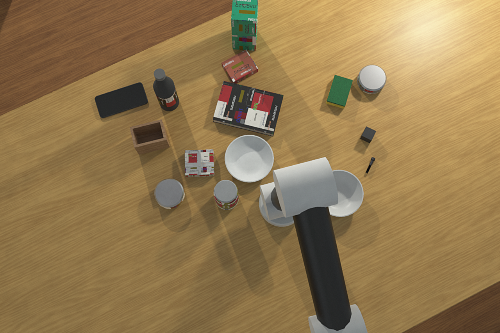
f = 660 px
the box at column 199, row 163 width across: 8 centimetres
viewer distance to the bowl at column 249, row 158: 194 centimetres
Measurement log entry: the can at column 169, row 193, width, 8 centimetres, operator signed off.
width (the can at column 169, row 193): 8 centimetres
